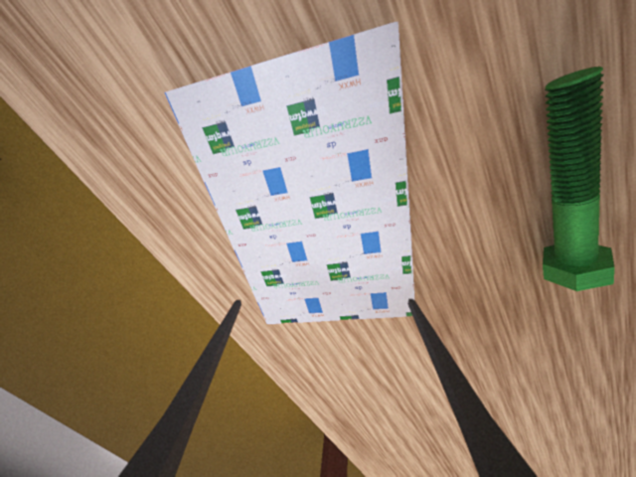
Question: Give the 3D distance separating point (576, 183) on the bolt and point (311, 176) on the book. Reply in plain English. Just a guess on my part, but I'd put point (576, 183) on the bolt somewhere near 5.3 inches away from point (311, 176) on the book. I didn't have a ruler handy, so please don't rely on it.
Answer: The distance is about 5.7 inches.

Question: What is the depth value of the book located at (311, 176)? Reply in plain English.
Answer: I'd say 6.4 inches.

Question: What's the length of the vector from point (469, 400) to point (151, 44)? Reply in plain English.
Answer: Close to 9.3 inches.

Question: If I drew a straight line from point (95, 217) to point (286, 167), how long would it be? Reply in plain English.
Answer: The distance is about 69.4 inches.

